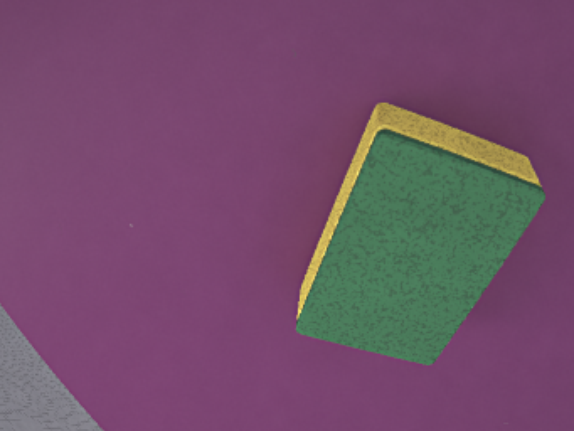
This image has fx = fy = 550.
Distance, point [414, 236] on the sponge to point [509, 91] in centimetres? Roughly 6.9cm
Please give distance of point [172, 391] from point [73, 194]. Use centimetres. Roughly 14.9cm
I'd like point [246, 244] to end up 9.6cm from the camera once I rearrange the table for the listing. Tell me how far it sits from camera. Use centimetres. Roughly 25.8cm
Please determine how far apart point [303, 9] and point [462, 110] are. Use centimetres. Roughly 7.3cm
